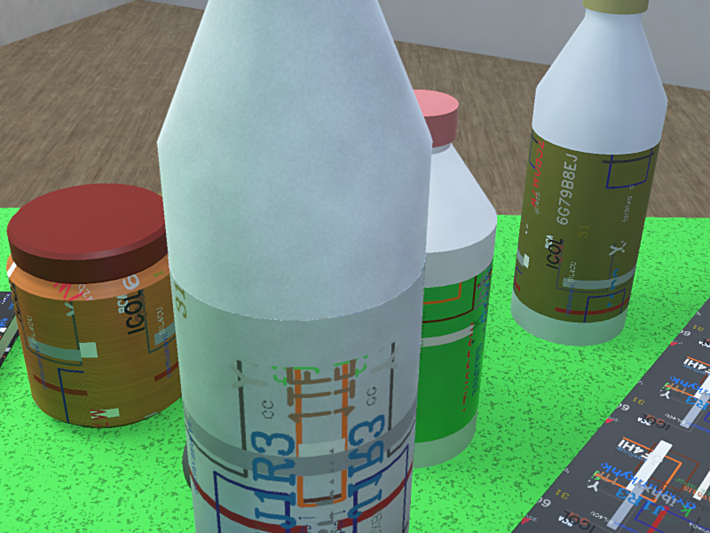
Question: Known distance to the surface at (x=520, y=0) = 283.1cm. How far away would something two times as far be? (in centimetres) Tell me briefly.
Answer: That would be 566.2cm.

